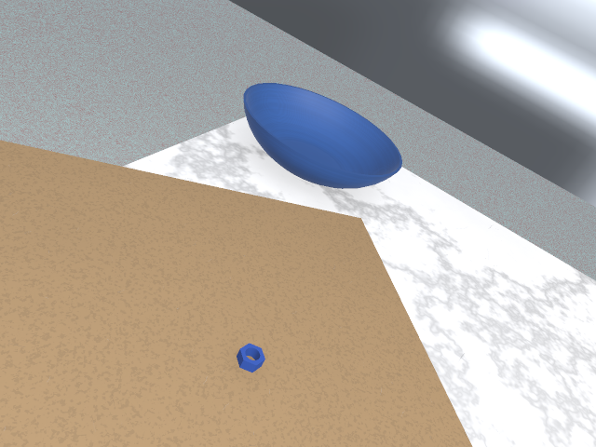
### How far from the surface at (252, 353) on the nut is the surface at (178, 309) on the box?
37 mm

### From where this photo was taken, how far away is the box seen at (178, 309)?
215 mm

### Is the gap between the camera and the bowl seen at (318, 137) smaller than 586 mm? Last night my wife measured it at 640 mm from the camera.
No

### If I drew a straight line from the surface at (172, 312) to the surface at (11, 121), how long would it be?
2230 mm

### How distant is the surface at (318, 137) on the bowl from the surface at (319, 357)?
441 mm

